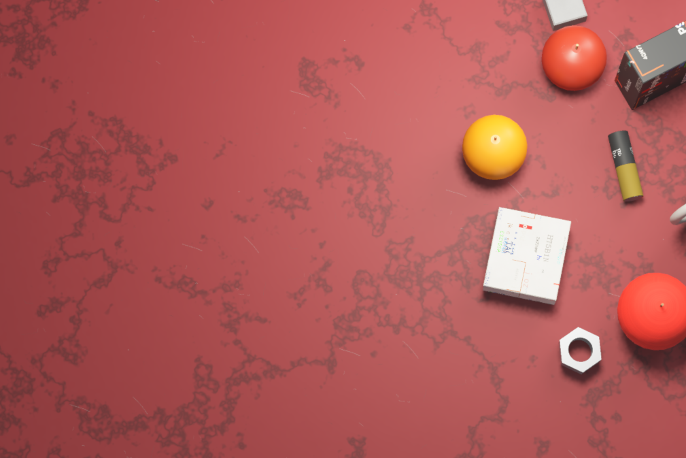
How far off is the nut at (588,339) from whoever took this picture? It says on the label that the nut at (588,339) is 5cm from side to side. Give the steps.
True size = 5.0 cm (given)
Opposite edges: (561, 363), (598, 337)
Apparent size = √((598 − 561)² + (363 − 337)²) = 45 px
Focal length ≈ 1440 px
Depth = focal length × true size / apparent size = 1440 × 5.0 / 45 = 160.0 cm
